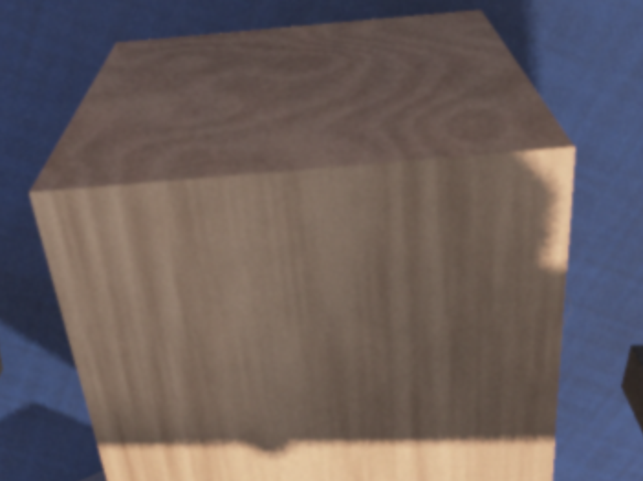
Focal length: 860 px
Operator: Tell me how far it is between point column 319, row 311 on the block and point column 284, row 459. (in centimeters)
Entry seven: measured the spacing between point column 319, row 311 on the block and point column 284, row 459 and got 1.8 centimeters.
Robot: 1.8
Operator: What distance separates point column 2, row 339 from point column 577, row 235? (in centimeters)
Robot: 8.3
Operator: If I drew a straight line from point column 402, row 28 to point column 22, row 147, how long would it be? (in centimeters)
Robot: 5.1
